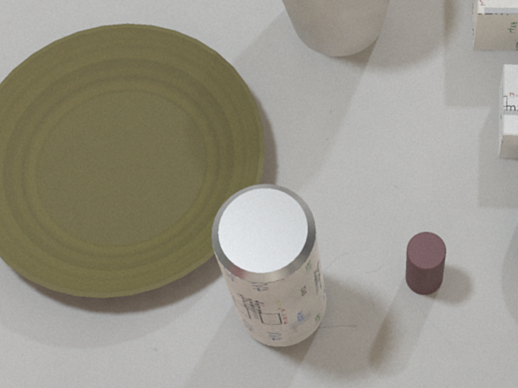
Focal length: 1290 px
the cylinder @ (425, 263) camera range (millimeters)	736
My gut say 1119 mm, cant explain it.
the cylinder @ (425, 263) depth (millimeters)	736
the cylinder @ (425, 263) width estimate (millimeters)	22
